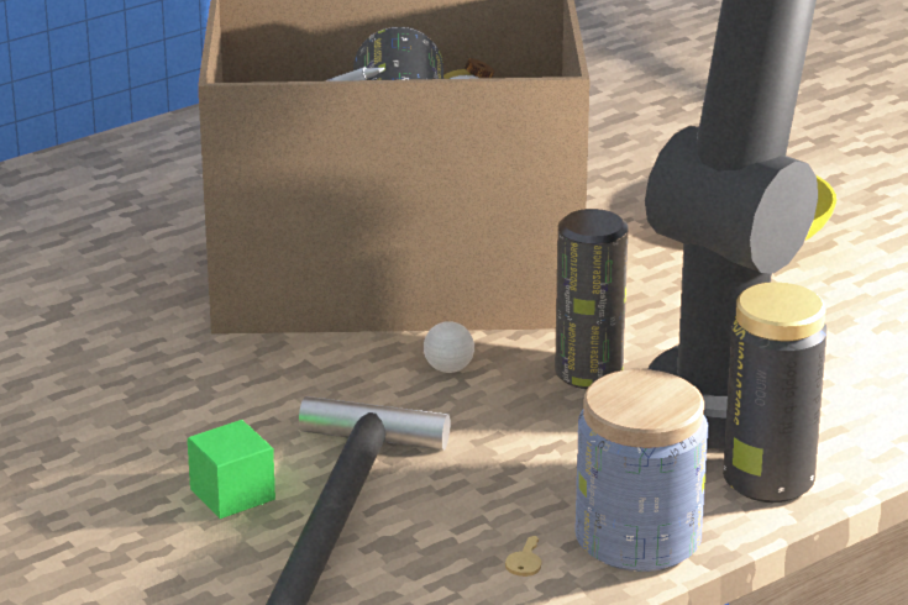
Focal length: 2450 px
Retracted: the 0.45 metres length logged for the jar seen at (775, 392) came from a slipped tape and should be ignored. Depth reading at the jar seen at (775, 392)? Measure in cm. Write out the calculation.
Physical size ~ 15.8 cm
Edge pixels: (768, 502), (782, 282)
Size in the image = sqrt((782 - 768)**2 + (502 - 282)**2) = 220 px
Depth = focal length * physical size / size in the image = 2450 * 15.8 / 220 = 176.0 cm
